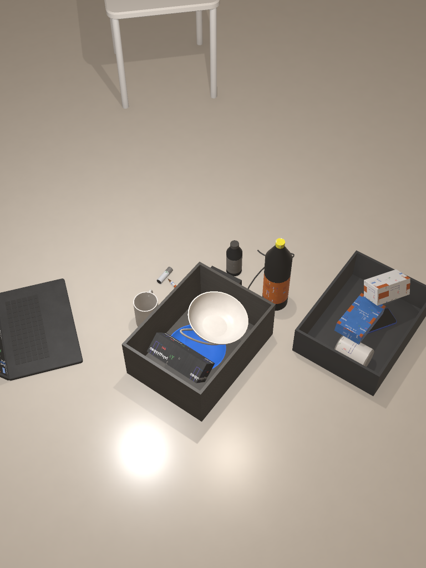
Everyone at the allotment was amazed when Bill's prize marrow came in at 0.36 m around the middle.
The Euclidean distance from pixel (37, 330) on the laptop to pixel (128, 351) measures 0.4 m.
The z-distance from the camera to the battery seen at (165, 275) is 2.74 m.
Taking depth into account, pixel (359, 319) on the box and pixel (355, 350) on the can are 0.11 m apart.
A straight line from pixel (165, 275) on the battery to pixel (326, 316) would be 0.58 m long.
